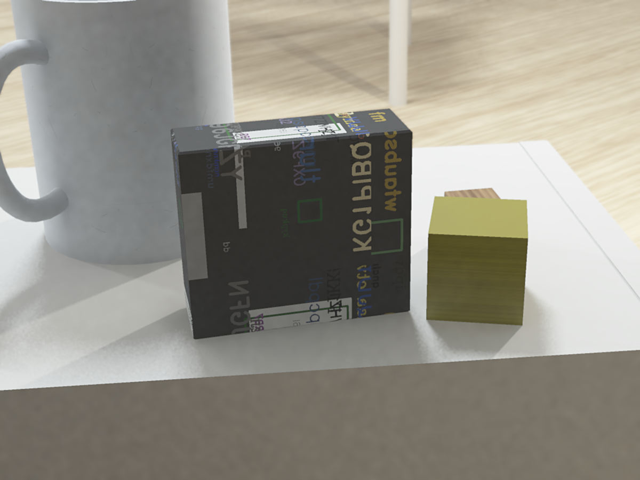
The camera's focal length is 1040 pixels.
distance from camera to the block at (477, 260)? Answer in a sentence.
The range from the camera to the block at (477, 260) is 38.9 cm.
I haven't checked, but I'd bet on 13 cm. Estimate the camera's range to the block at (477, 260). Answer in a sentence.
Seen from the camera, the block at (477, 260) lies at a depth of 38.9 cm.
